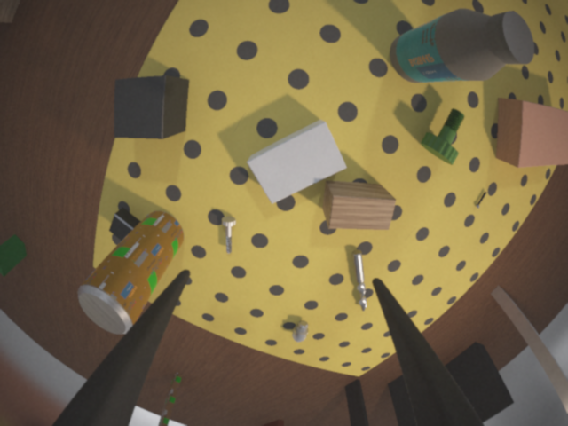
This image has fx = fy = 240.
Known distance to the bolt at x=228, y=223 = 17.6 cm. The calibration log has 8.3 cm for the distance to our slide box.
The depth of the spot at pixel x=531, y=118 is 11.2 cm.
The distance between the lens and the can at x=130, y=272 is 11.9 cm.
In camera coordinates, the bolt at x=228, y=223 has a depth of 17.6 cm.
